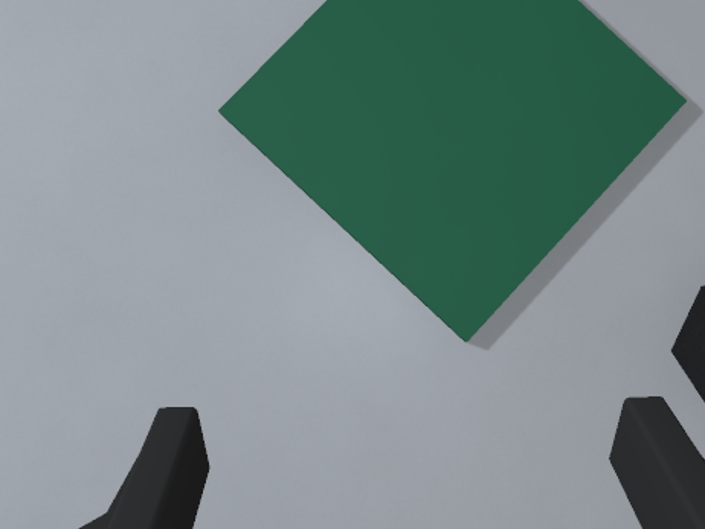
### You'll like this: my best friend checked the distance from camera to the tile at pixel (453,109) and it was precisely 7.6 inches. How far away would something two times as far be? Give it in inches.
Going by the figure you gave, it's 15.2 inches.

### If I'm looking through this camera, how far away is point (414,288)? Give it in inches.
Depth: 7.4 inches.

